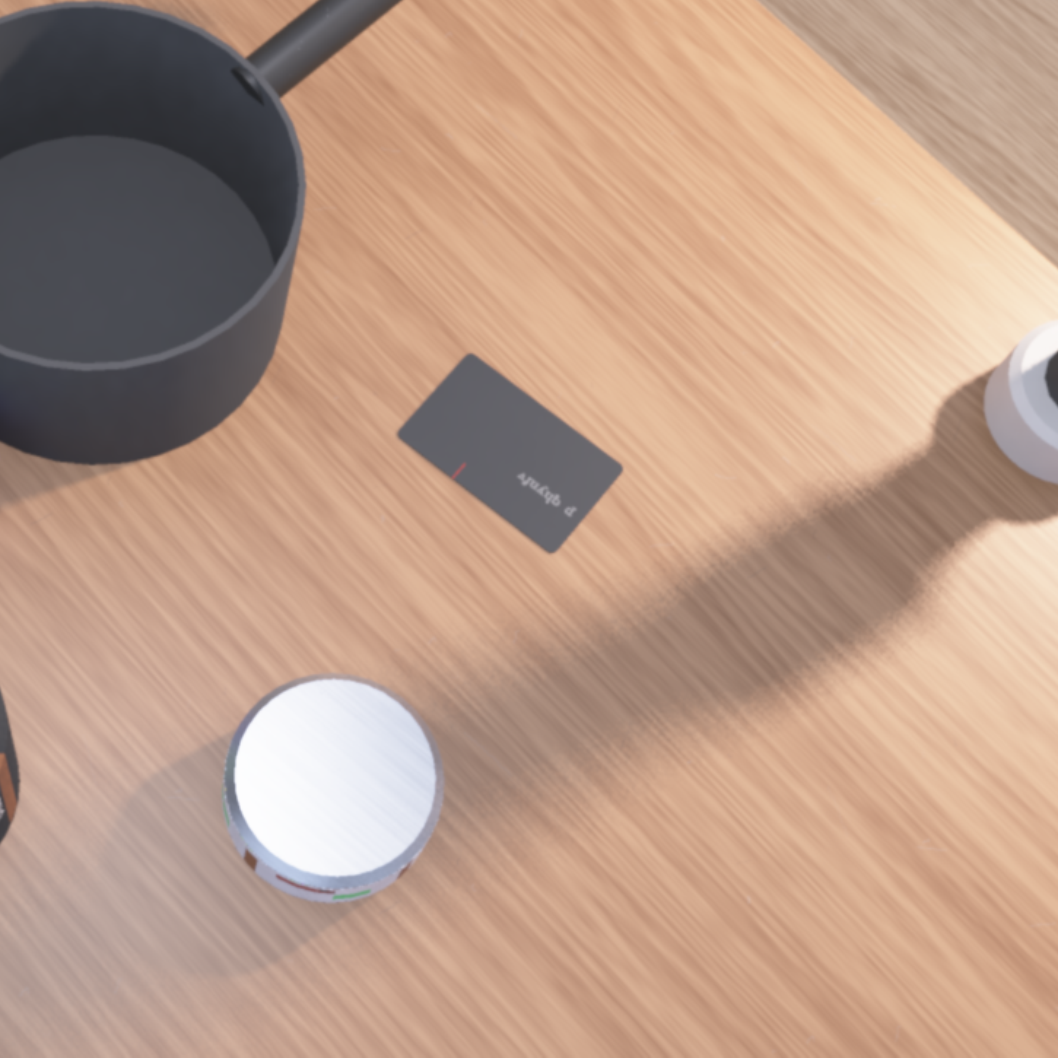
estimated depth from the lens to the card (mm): 842
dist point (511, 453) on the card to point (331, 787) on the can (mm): 181
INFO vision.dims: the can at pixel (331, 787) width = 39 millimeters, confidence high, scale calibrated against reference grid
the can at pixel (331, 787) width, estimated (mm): 39
